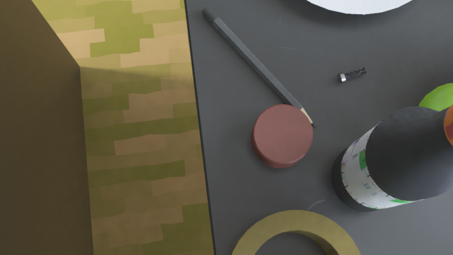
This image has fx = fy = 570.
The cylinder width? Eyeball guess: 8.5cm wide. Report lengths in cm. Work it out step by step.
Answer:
Distance ≈ 47.8 cm
Opposite edges: (258, 158), (303, 113)
Size in pixels = √((303 - 258)² + (158 - 113)²) = 64 px
Real size = distance · size in pixels / focal length = 47.8 · 64 / 570 = 5.4 cm
